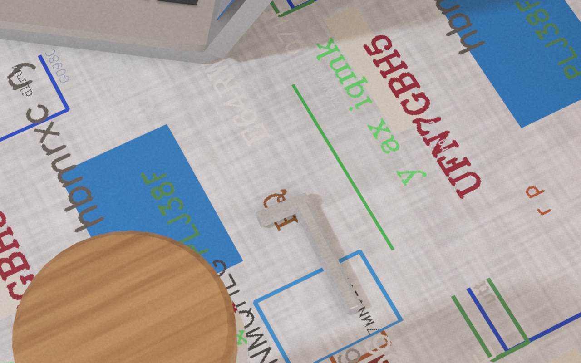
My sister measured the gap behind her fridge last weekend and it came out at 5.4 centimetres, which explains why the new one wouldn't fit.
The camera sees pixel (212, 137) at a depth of 61.2 centimetres.
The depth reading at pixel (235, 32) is 60.1 centimetres.
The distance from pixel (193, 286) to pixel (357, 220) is 17.7 centimetres.
